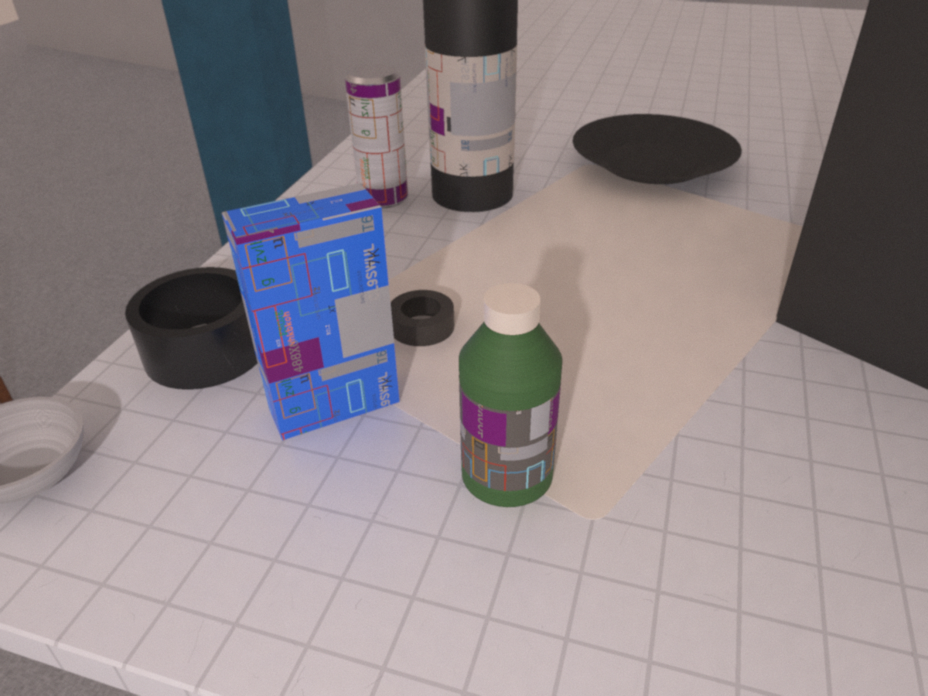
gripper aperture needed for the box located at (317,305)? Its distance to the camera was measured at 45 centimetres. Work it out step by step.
Depth = 45.0 cm (as stated)
Edge pixels: (249, 327), (389, 293)
Apparent size = sqrt((389 - 249)**2 + (327 - 293)**2) = 144 px
Focal length ~ 740 px
Actual size = depth * apparent size / focal length = 45.0 * 144 / 740 = 8.8 cm
